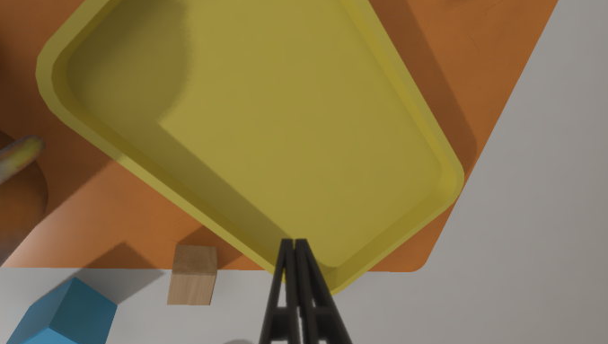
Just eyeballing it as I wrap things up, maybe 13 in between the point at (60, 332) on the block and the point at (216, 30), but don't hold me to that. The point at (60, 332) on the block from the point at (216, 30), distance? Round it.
Estimated: 8 in.

